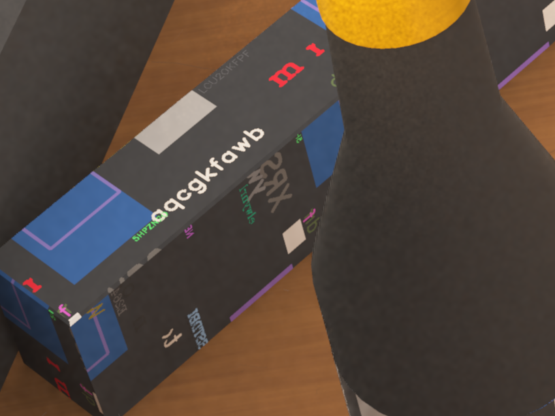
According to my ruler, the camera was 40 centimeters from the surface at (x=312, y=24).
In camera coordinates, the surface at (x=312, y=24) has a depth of 40 centimeters.
